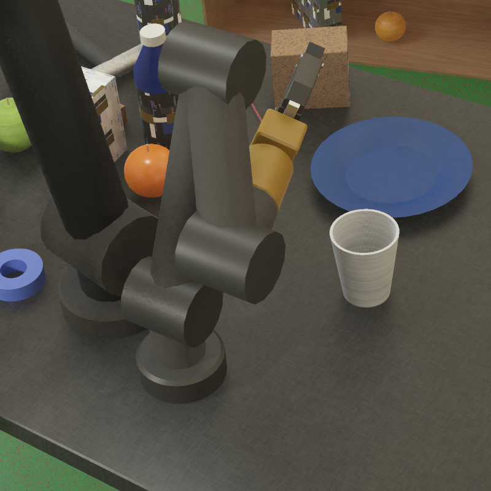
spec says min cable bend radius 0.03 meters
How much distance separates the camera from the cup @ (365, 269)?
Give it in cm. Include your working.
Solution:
Real span ≈ 6.4 cm
Endpoints: (337, 264), (396, 250)
Span in the image = sqrt((396 - 337)^2 + (264 - 250)^2) = 61 px
Focal length ≈ 1480 px
Distance = focal length * real span / span in the image = 1480 * 6.4 / 61 = 155.3 cm
